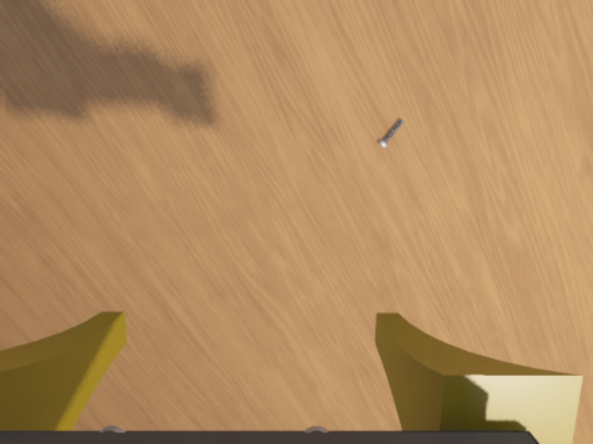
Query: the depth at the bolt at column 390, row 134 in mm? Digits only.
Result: 340
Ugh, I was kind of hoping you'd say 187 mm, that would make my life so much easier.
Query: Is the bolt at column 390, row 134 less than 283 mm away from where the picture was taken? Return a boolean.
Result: false
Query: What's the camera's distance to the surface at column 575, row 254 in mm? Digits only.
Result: 371
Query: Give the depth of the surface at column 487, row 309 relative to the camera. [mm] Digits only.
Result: 408
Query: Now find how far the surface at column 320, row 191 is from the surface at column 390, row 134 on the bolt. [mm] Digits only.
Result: 80
